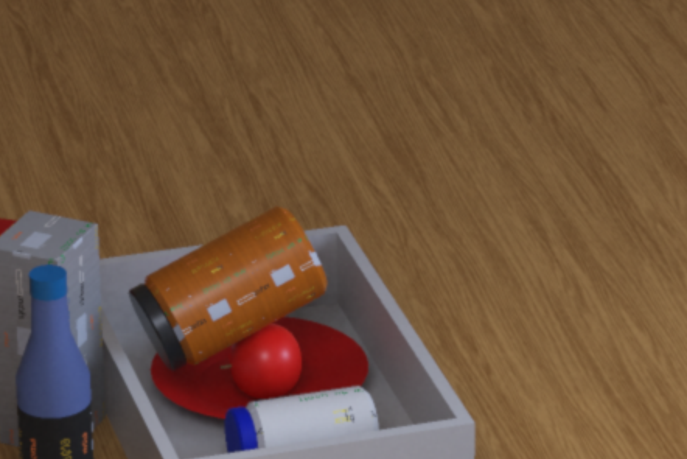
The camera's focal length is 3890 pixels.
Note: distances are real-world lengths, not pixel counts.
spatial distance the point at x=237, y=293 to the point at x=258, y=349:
7 cm.
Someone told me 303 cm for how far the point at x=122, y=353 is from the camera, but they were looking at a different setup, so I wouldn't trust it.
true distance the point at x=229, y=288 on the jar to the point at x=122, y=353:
11 cm.
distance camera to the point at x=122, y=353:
333 cm.
